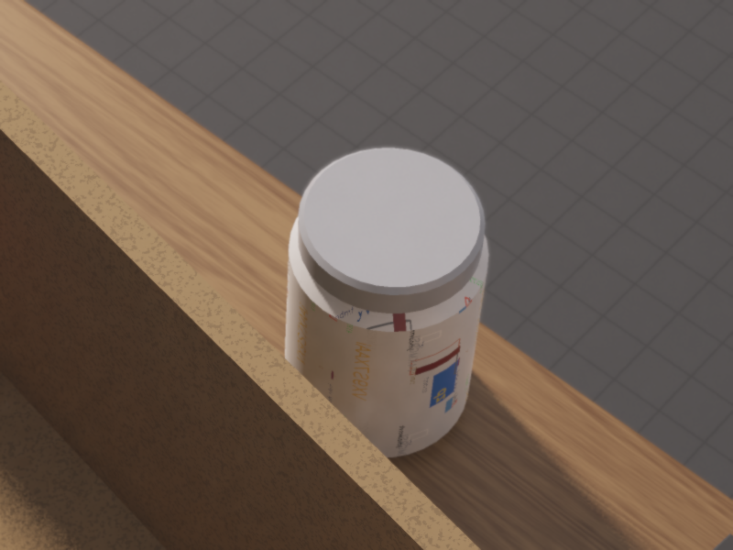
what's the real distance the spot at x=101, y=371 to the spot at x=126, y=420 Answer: around 2cm
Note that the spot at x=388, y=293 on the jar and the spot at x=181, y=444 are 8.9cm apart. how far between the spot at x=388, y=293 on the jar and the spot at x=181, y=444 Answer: 8.9cm
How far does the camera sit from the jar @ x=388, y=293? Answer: around 76.9cm
